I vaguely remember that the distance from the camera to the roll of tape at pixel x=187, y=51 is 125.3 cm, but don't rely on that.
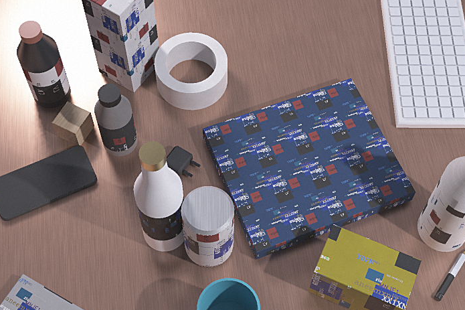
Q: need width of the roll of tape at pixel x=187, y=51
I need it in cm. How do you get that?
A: Depth ≈ 115.1 cm
Opposite edges: (155, 71), (227, 71)
Size in pixels = 227 - 155 = 72 px
Focal length ≈ 770 px
True size = depth × size in pixels / focal length = 115.1 × 72 / 770 = 10.8 cm
